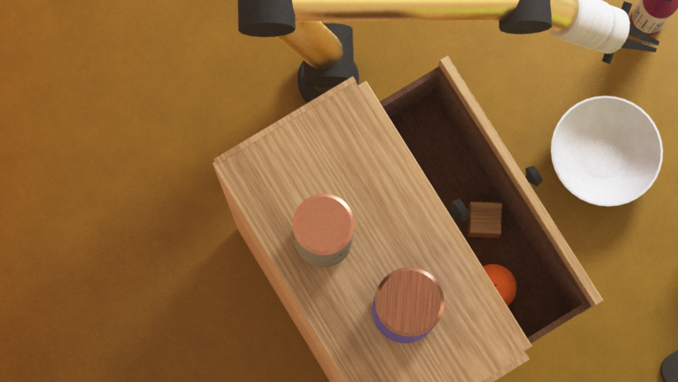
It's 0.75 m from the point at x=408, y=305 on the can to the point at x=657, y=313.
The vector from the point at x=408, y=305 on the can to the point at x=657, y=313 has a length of 0.75 m.
